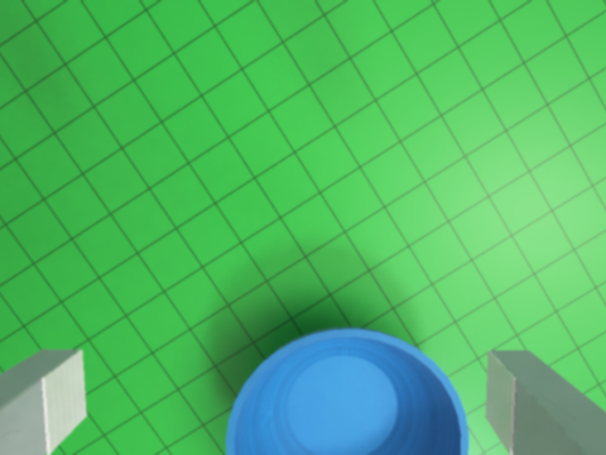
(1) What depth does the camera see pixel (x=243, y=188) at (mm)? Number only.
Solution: 208
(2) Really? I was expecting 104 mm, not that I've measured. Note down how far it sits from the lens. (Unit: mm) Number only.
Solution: 208
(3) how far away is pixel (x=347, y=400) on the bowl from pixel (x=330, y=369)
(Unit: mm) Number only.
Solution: 16
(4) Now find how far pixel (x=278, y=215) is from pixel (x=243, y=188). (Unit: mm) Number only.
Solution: 19
